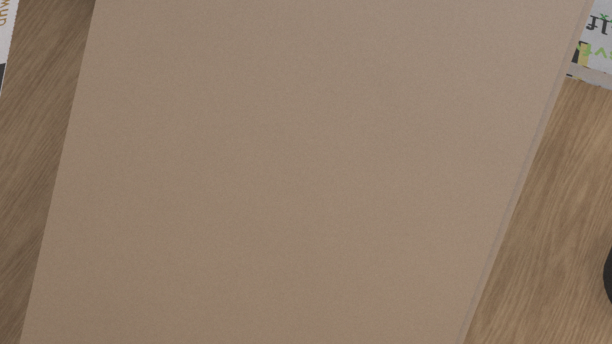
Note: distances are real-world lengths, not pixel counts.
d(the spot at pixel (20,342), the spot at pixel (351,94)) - 25 centimetres
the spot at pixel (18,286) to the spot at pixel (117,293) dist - 18 centimetres
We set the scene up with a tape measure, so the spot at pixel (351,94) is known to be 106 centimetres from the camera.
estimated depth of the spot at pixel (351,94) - 106 centimetres
